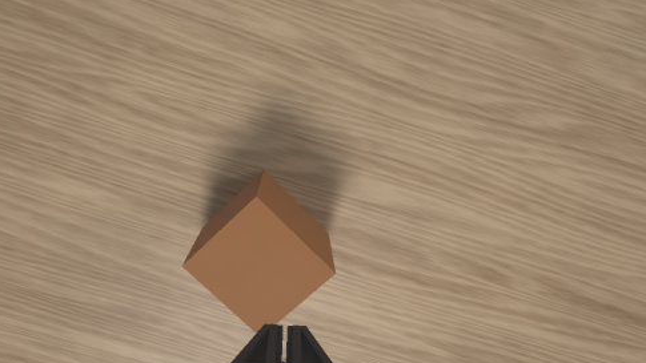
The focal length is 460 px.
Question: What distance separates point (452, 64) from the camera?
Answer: 23.4 cm

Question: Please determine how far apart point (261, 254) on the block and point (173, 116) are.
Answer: 8.7 cm

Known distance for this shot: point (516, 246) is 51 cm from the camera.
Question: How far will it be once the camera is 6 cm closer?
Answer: 45 cm

